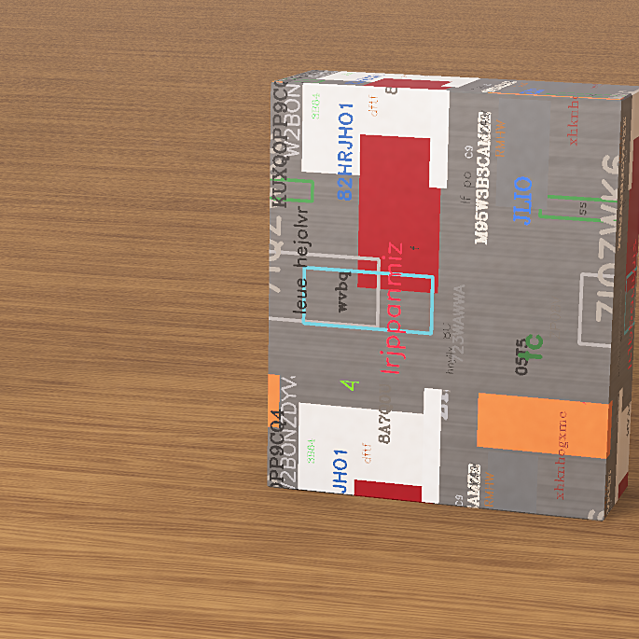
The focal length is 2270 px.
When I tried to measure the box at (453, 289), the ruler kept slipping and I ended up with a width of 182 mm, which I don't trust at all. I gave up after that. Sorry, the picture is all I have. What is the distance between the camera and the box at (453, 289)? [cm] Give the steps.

Actual size: about 17.1 cm
Edges: (269, 287), (634, 303)
Size in the image = sqrt((634 - 269)^2 + (303 - 287)^2) = 365 px
Depth = focal length * actual size / size in the image = 2270 * 17.1 / 365 = 106.3 cm
